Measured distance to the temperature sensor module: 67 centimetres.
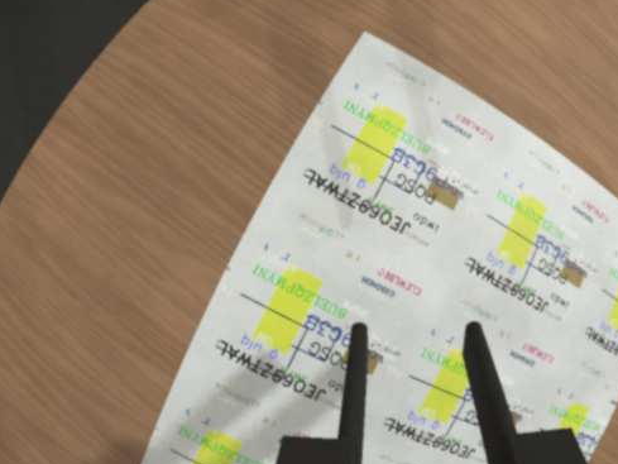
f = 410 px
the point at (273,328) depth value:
16 centimetres
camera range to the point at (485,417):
8.8 centimetres
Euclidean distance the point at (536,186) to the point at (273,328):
13.3 centimetres
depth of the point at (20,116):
103.7 centimetres
